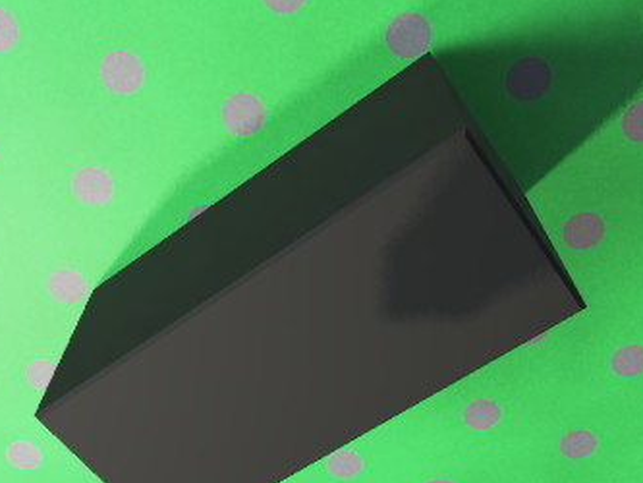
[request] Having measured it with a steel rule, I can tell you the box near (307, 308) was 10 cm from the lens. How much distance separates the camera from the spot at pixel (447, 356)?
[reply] 10.3 cm.
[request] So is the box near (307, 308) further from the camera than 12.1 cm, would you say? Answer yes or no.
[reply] No.
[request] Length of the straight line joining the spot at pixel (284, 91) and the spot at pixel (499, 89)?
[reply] 2.9 cm.
